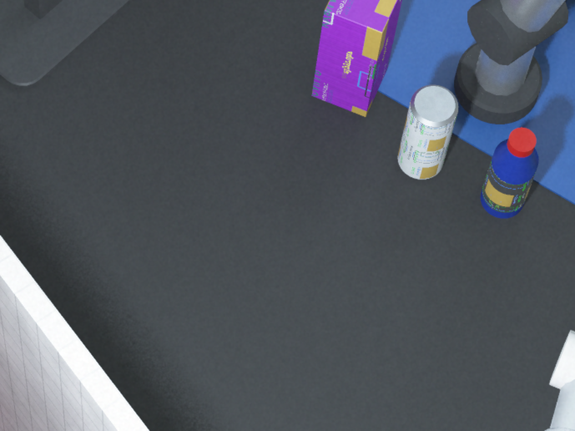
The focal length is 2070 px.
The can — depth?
2.26 m.

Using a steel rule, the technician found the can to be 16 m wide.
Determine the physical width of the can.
It looks closer to 0.05 m, so I'd double-check that 16 m.

